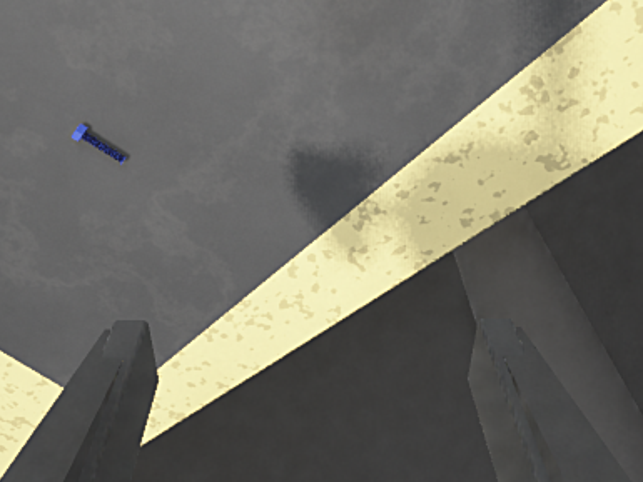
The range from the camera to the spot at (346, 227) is 25.3 cm.
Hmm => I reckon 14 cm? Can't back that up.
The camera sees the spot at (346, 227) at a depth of 25.3 cm.
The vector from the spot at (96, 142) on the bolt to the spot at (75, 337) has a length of 10.9 cm.
